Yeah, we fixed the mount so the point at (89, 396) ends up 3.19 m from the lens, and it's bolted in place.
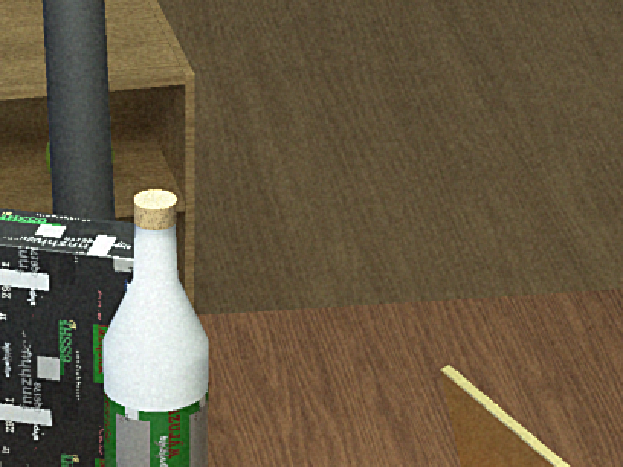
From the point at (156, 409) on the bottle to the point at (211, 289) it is 3.11 m.
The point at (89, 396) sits 3.19 m from the camera.
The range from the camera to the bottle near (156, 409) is 3.04 m.
